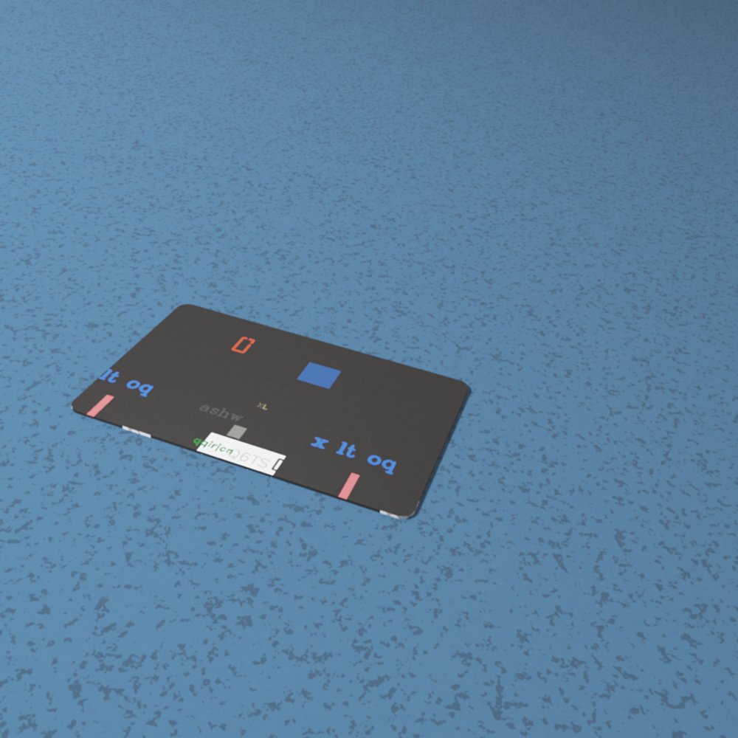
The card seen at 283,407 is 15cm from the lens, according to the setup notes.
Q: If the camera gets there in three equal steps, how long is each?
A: 5cm
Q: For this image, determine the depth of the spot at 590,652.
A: 11.4cm
